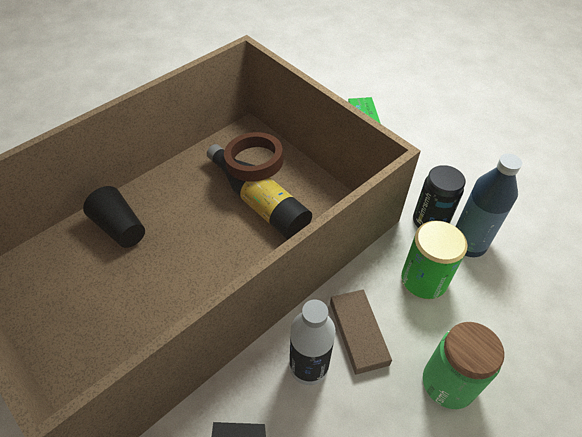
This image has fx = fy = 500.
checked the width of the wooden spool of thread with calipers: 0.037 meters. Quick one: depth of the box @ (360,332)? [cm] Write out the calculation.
Actual size ~ 5.4 cm
Opposite edges: (342, 337), (377, 325)
Size in pixels = sqrt((377 - 342)**2 + (337 - 325)**2) = 37 px
Distance from the camera = focal length * actual size / size in pixels = 500 * 5.4 / 37 = 73.0 cm
